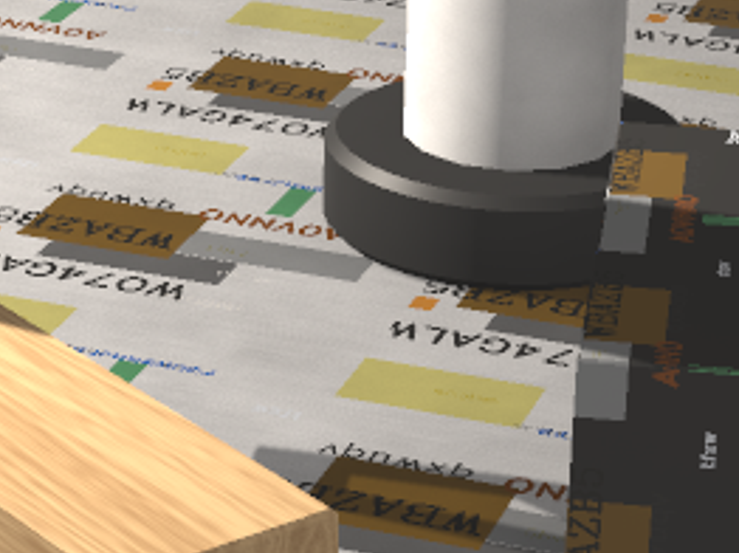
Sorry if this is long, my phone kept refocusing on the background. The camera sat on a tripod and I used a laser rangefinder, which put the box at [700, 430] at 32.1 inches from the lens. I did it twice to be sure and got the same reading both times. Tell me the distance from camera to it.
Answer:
32.1 inches
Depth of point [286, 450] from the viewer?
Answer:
38.9 inches
